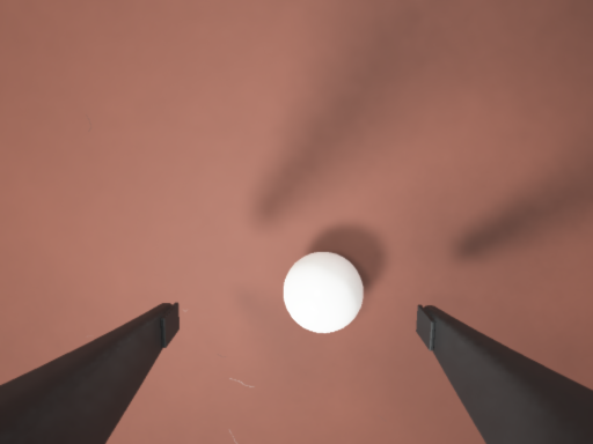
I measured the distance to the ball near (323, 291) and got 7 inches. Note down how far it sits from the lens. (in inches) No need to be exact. 7 inches
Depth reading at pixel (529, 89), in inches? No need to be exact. 7 inches
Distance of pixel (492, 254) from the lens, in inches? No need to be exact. 8 inches
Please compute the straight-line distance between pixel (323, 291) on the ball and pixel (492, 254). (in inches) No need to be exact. 4 inches
